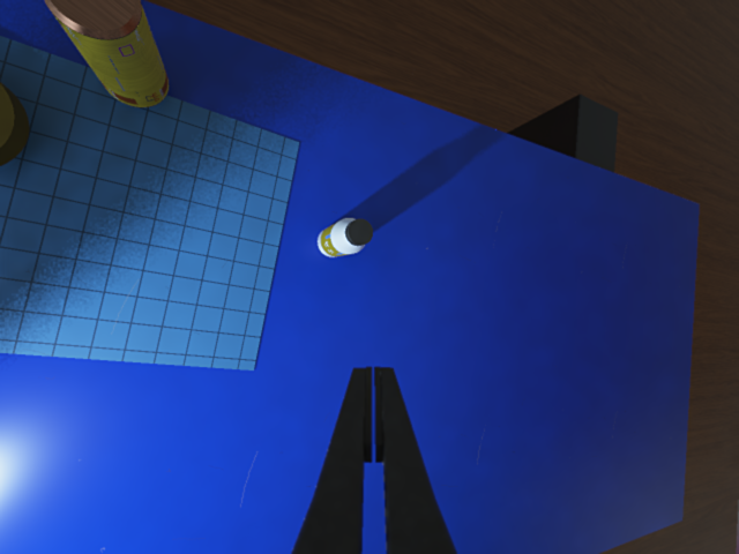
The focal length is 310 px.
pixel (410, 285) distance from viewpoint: 20 inches
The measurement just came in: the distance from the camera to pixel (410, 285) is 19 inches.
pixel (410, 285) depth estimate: 19 inches
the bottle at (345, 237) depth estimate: 13 inches
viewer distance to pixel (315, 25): 47 inches
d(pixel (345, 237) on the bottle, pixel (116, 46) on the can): 10 inches
